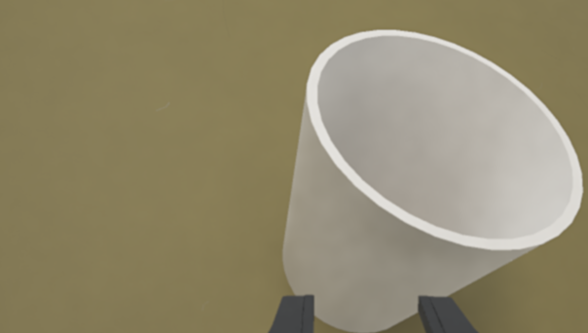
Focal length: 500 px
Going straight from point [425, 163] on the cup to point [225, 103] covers 10.9 cm.
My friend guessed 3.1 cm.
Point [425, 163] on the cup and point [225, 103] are 10.9 cm apart.
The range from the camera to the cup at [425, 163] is 20.6 cm.
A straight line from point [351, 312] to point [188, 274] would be 6.5 cm long.
